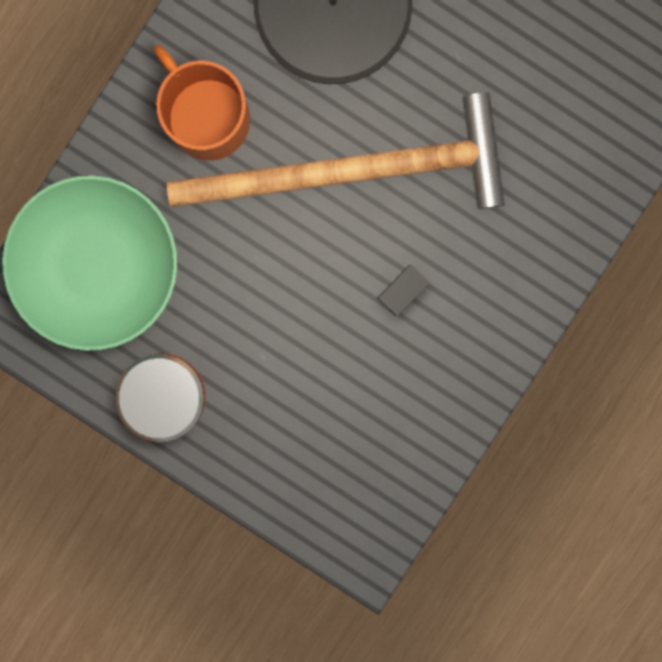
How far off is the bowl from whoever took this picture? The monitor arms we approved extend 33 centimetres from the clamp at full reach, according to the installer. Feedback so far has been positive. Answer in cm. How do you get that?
Real size ≈ 16.6 cm
Opposite edges: (3, 263), (175, 263)
Apparent size = 175 − 3 = 172 px
Focal length ≈ 1370 px
Distance from the camera = focal length × real size ÷ apparent size = 1370 × 16.6 ÷ 172 = 132.2 cm
